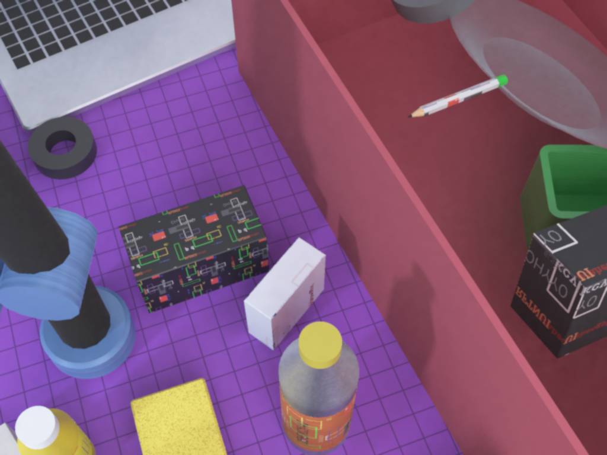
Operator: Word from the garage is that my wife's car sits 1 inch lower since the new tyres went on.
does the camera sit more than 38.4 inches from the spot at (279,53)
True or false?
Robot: False
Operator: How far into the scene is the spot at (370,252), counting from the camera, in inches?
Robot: 28.8
